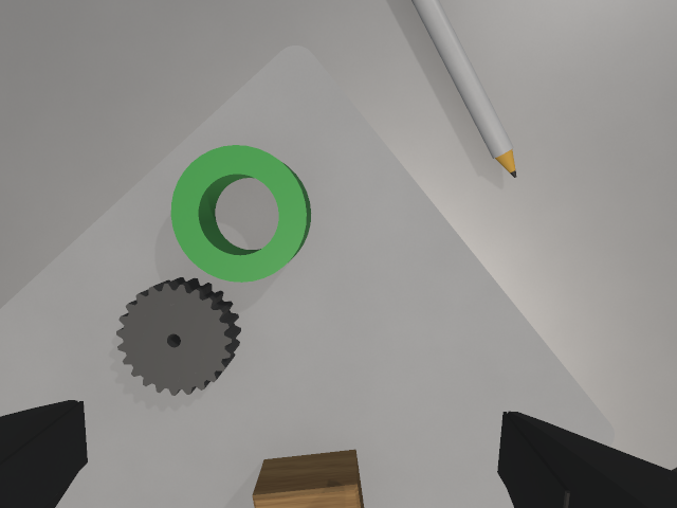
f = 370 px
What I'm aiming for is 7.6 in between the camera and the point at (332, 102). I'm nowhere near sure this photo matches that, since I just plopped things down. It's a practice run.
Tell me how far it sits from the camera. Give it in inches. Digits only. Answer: 6.3
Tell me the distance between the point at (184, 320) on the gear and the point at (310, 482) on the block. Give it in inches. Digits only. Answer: 3.5
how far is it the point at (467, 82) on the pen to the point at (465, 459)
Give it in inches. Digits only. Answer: 6.7
